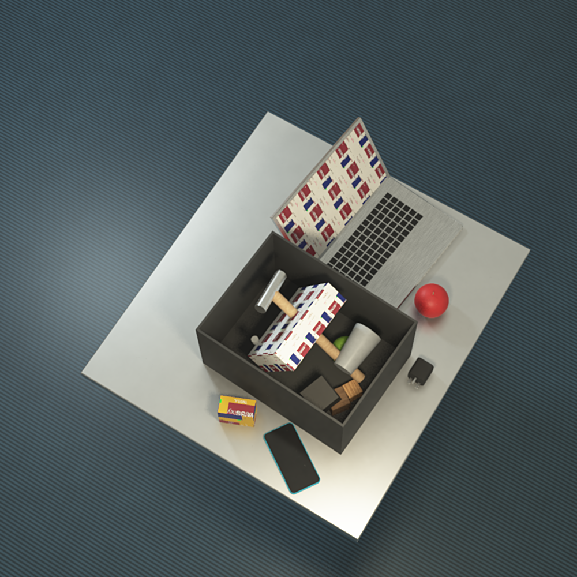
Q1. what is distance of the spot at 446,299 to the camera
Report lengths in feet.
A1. The camera is separated from the spot at 446,299 by 10 feet.

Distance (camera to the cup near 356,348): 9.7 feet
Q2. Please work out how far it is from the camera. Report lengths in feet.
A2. The cup near 356,348 sits 9.7 feet from the camera.

